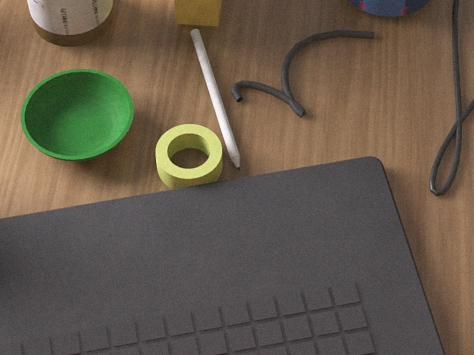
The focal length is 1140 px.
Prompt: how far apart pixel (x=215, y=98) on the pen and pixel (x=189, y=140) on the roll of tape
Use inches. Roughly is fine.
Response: Estimated: 2 inches.

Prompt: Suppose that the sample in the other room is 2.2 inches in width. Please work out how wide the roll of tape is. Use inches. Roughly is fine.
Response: Approximately 2 inches.

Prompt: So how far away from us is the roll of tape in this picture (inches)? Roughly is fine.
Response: The camera is 34 inches from the roll of tape.

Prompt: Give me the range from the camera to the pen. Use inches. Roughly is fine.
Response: Around 35 inches.

